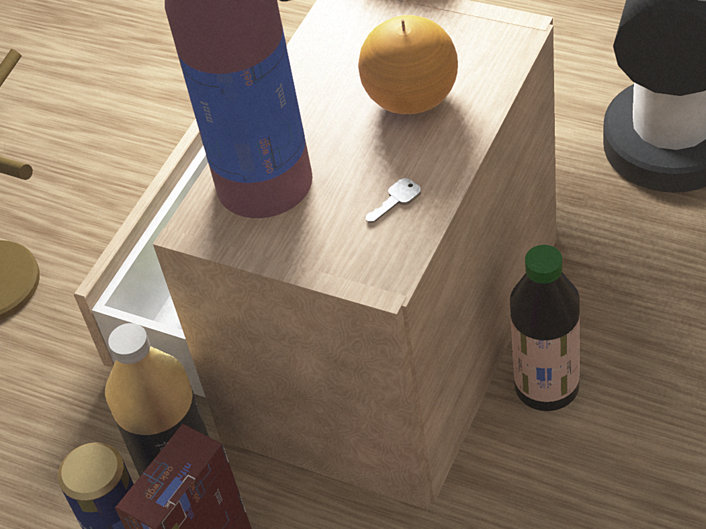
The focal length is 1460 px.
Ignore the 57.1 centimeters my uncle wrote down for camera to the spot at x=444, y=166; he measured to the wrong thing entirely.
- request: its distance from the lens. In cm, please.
~111.9 centimeters
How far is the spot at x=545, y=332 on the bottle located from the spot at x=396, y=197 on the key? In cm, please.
~19.5 centimeters
